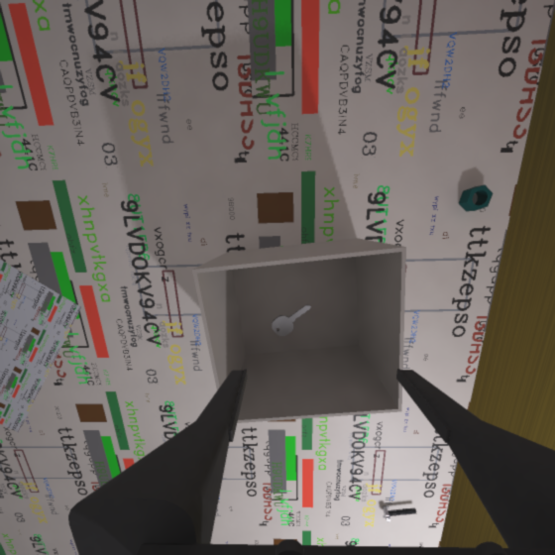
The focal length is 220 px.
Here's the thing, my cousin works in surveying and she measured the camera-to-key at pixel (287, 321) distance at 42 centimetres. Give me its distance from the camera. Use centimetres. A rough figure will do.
42 centimetres
